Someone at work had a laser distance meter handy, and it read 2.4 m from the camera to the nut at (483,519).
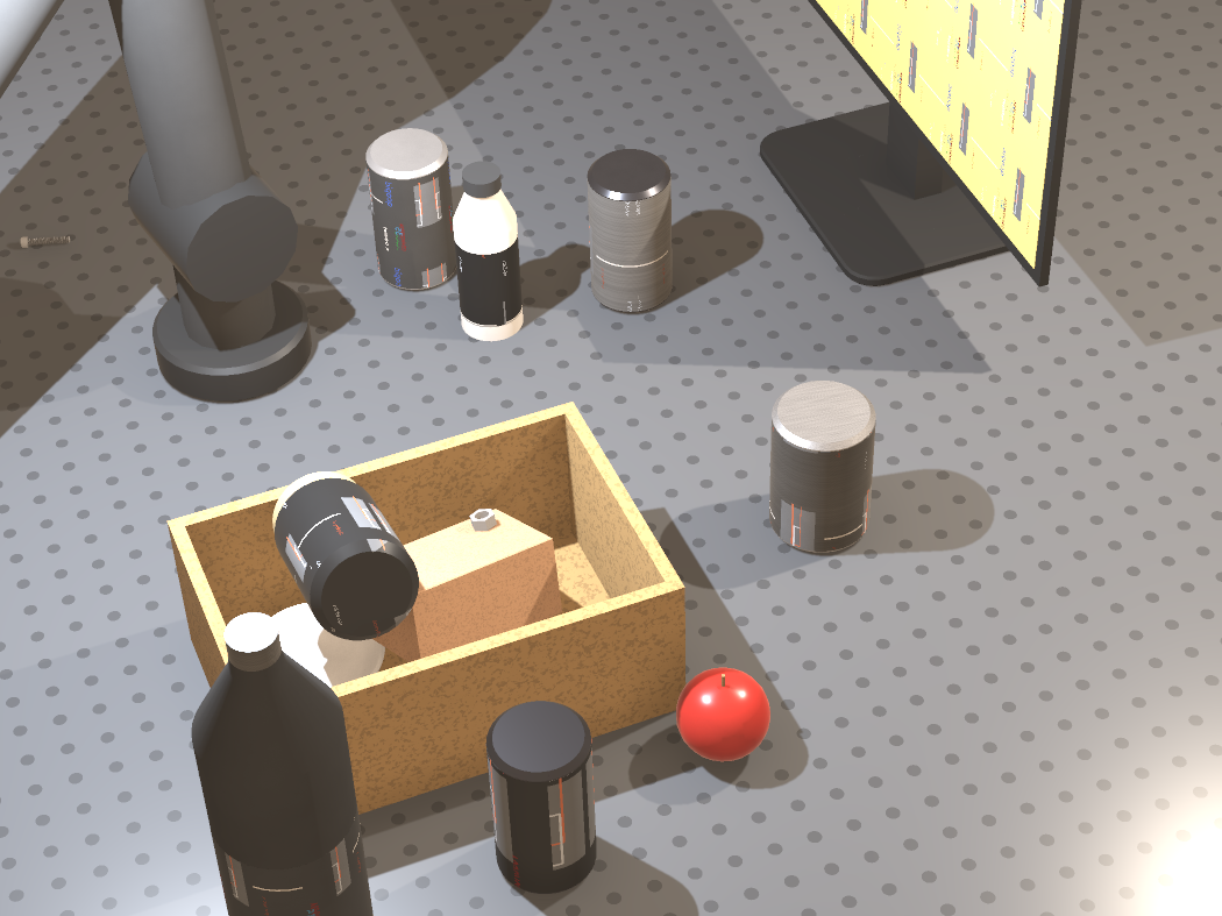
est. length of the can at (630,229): 0.18 m
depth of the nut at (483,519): 2.4 m
